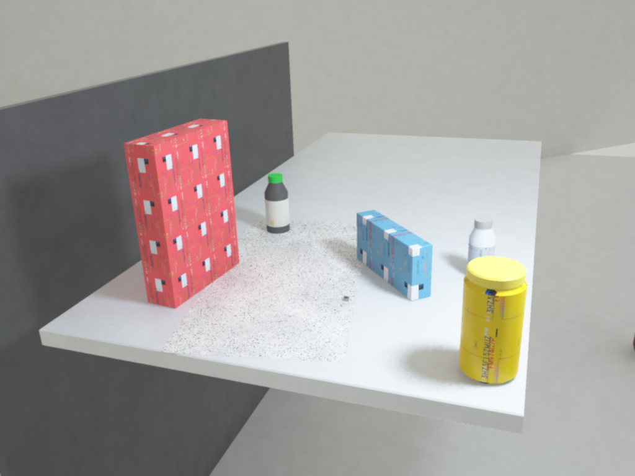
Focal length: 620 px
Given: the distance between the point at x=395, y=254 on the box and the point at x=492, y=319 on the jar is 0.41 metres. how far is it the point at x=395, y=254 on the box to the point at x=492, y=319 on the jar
0.41 metres
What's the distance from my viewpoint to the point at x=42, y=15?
Roughly 4.539 metres
